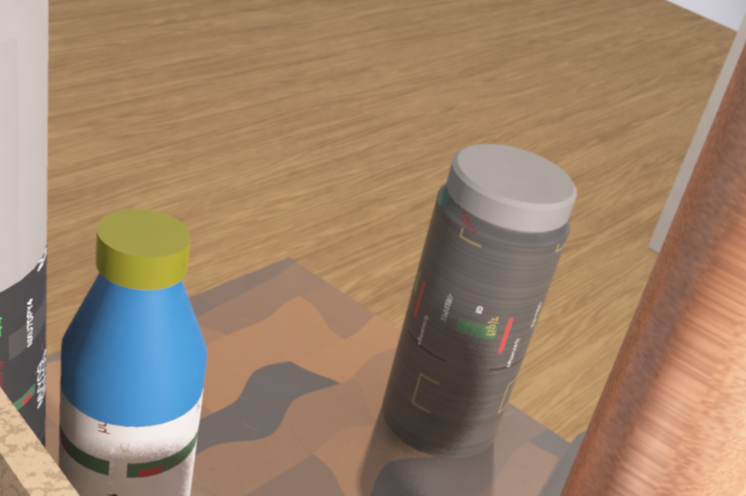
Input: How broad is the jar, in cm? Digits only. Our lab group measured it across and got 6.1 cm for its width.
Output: 6.1
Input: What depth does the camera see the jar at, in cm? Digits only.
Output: 45.9
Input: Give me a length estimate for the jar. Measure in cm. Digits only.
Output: 15.8
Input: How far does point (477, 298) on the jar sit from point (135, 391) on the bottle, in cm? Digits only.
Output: 17.1
